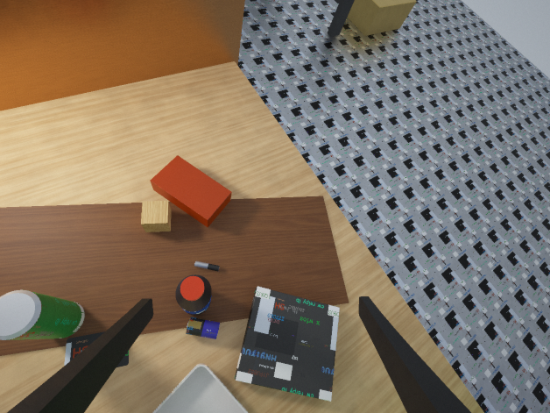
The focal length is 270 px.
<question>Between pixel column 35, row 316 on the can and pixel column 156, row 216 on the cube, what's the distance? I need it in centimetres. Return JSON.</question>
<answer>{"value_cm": 21.1}</answer>
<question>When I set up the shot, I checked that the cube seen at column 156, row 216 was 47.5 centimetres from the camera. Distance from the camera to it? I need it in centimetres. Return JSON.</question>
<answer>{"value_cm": 47.5}</answer>
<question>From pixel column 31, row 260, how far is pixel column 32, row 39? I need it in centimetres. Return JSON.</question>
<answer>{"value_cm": 38.6}</answer>
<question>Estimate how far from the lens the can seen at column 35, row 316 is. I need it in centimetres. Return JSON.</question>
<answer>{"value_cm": 30.6}</answer>
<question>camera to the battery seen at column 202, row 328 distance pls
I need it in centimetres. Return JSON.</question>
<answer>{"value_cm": 43.3}</answer>
